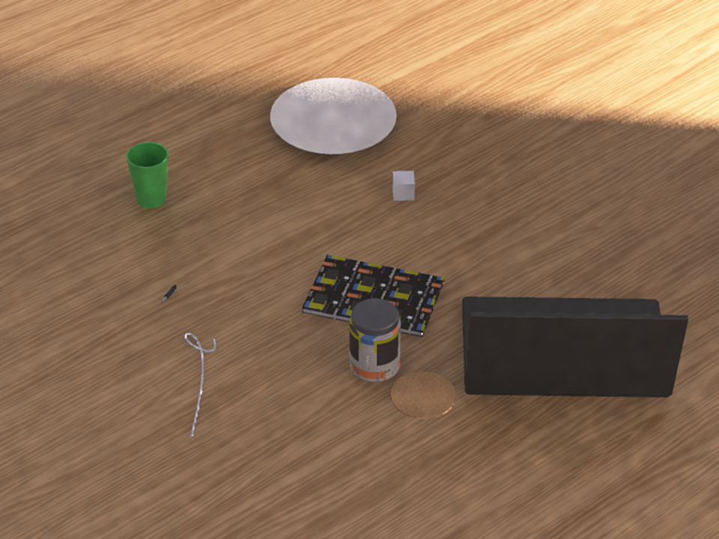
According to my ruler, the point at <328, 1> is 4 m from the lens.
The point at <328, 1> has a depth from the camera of 4 m.
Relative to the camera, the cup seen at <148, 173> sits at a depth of 3.4 m.
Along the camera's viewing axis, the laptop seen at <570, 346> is 3 m out.
